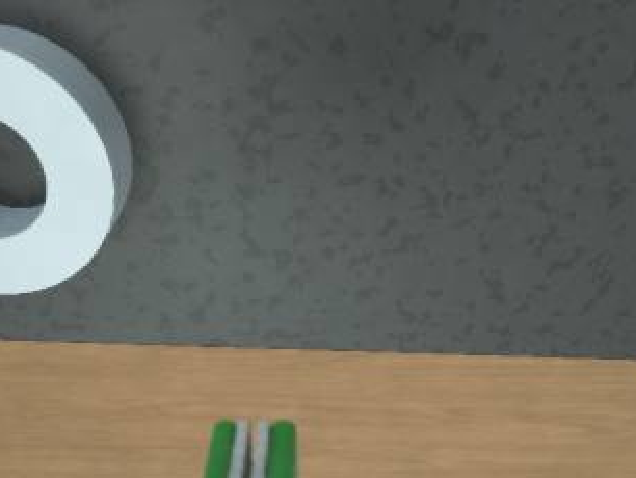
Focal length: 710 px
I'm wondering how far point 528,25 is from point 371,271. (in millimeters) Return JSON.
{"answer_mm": 75}
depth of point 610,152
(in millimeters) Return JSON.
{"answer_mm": 186}
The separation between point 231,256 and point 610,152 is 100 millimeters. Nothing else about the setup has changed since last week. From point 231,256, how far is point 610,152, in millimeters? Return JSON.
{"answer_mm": 100}
